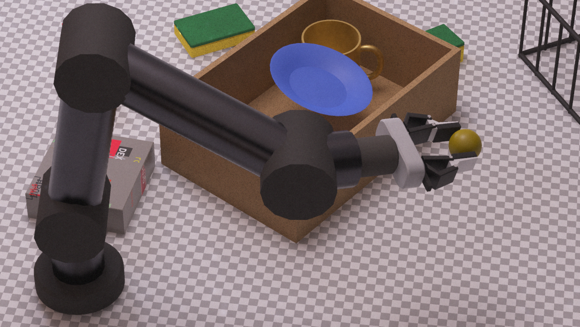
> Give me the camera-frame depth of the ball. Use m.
Its depth is about 2.33 m.
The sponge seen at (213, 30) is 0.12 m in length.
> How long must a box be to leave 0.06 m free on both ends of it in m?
That would be 0.24 m.
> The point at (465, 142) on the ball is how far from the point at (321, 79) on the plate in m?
Straight line: 0.43 m.
